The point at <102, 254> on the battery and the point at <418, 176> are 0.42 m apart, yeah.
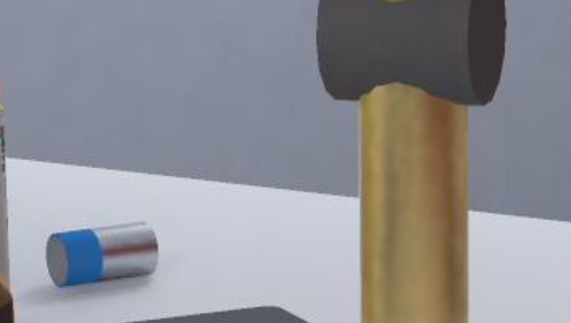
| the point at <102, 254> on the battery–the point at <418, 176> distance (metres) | 0.42 |
